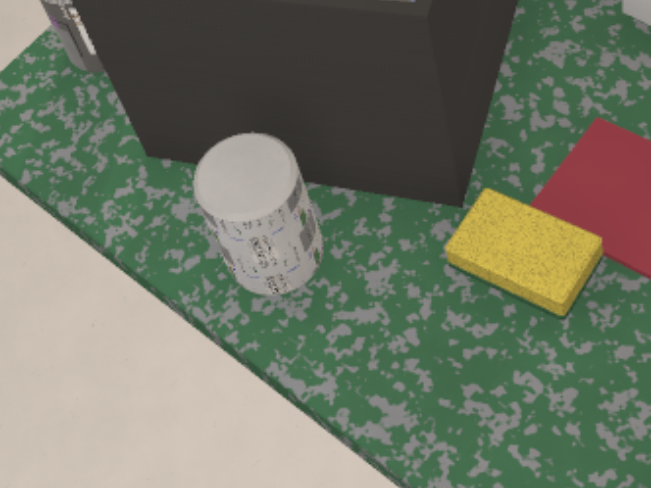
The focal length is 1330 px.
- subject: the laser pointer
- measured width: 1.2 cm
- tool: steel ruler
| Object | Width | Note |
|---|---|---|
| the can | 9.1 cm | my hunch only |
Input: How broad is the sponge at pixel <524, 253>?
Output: 6.4 cm.
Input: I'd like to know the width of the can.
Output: 6.9 cm.
